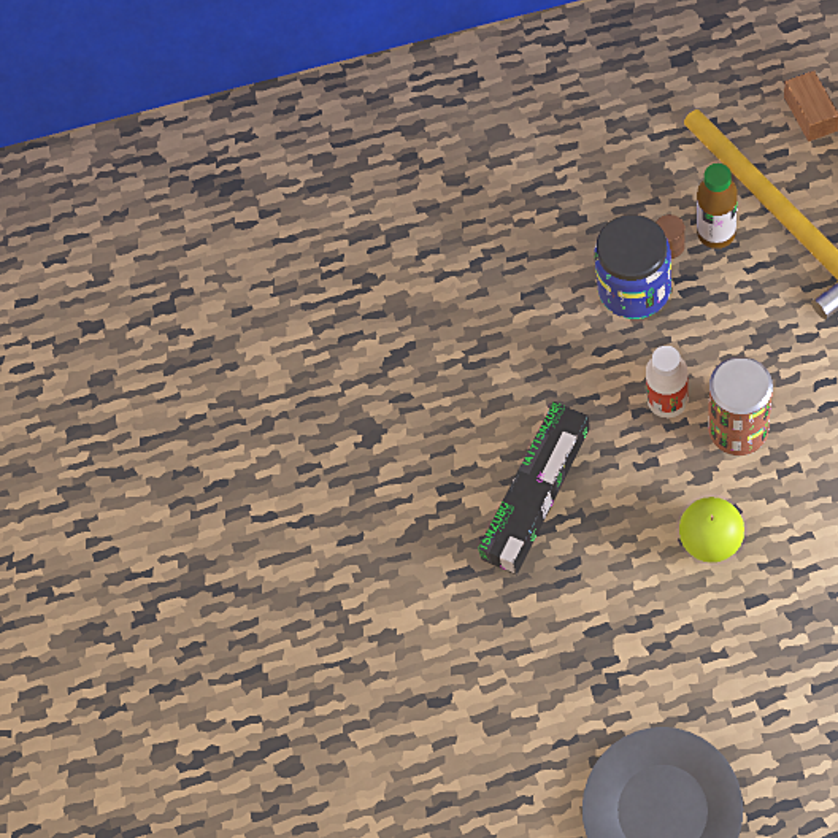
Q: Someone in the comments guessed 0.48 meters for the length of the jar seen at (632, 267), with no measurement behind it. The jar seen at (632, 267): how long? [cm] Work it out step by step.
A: Distance ≈ 192.3 cm
Endpoints: (628, 214), (637, 317)
Span in the image = sqrt((637 - 628)^2 + (317 - 214)^2) = 103 px
Focal length ≈ 1720 px
Actual span = distance * span in the image / focal length = 192.3 * 103 / 1720 = 11.5 cm
